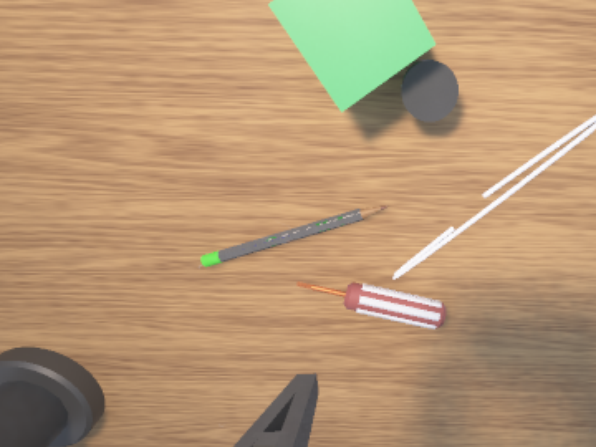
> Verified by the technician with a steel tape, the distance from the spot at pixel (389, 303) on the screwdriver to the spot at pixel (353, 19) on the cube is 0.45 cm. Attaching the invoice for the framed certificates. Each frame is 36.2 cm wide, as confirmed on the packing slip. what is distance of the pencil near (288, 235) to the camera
30.8 cm.
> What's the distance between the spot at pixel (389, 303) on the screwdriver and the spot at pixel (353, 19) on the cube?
Roughly 17.3 cm. The 0.45 cm figure must have the wrong number or unit.
